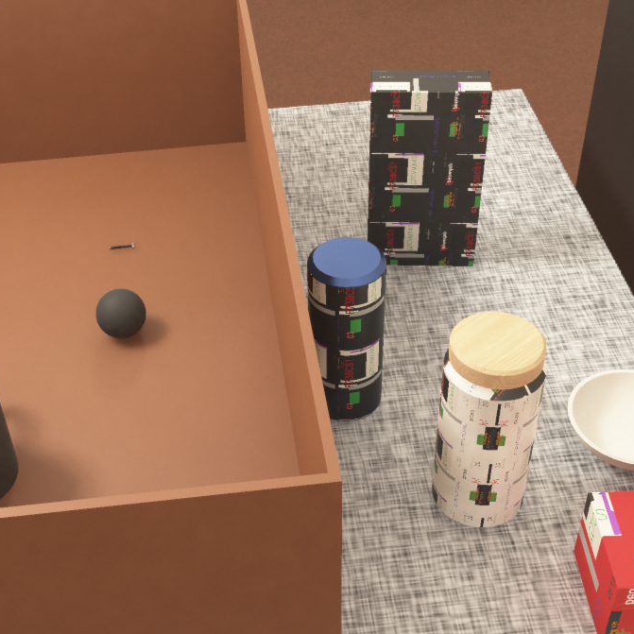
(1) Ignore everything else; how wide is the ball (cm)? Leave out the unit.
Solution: 3.9
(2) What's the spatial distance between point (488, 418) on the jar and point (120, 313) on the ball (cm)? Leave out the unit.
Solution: 32.3
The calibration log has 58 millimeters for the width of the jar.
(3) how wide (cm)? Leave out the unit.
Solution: 5.8
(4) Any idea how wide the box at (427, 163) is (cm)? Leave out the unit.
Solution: 9
